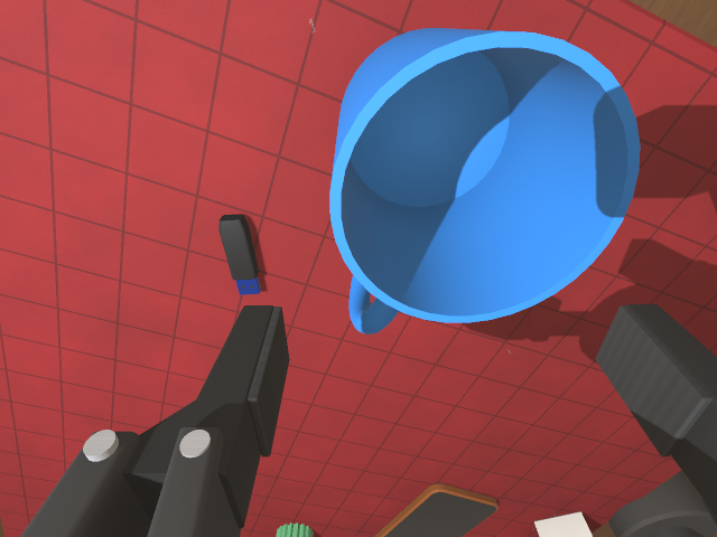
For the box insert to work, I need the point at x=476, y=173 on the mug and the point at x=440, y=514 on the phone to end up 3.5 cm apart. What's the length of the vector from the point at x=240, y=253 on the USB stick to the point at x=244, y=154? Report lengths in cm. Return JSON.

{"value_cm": 5.2}

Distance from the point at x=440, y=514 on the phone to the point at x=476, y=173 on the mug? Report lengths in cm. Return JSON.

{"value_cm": 33}

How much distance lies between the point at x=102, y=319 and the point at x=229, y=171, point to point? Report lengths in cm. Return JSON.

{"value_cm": 13.6}

